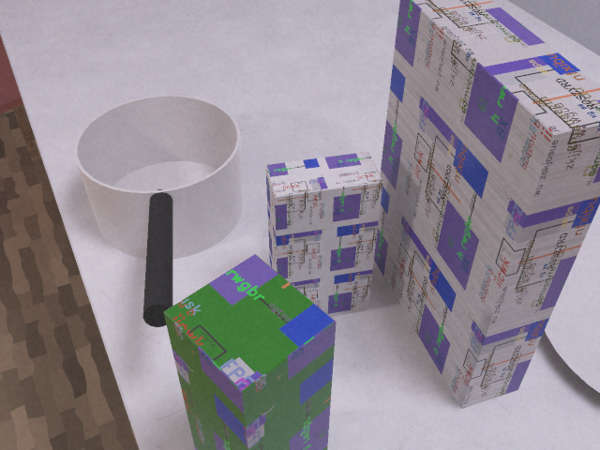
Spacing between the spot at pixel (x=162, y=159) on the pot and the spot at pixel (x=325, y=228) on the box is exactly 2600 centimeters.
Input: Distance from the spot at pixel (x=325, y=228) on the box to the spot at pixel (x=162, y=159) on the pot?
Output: I think there's been a mix-up: it looks like 32.3 centimeters, not 2600 centimeters.
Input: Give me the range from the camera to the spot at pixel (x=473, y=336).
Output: 49.4 centimeters.
